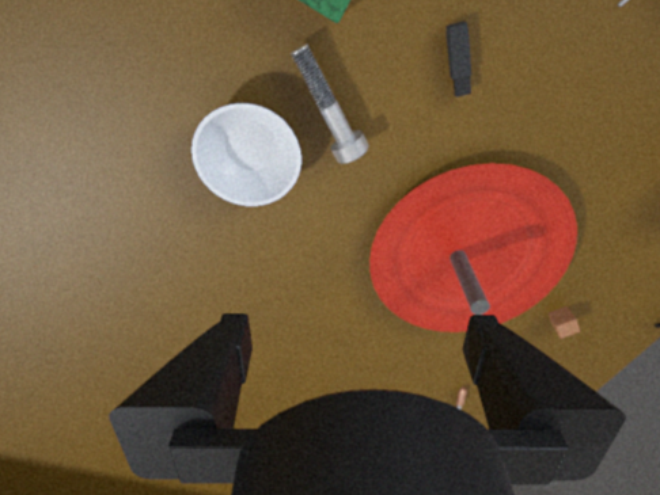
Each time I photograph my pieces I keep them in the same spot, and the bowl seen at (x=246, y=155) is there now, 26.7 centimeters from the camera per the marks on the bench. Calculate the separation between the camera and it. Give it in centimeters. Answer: 26.7
